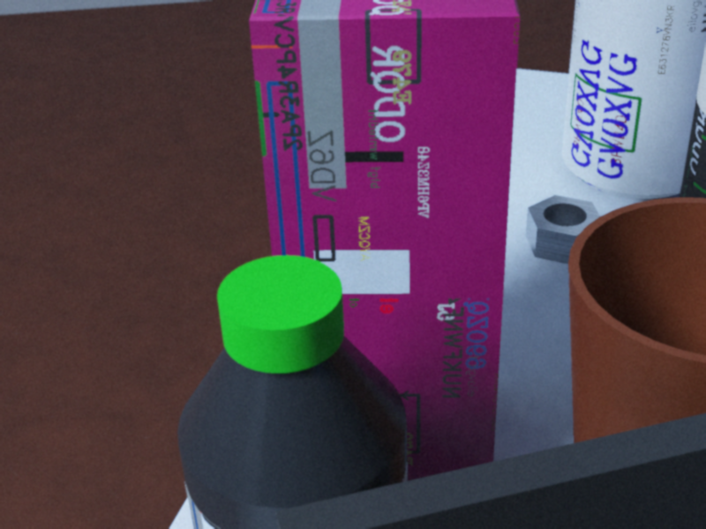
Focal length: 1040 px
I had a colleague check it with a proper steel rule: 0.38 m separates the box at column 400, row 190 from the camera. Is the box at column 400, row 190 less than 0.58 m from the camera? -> Yep.
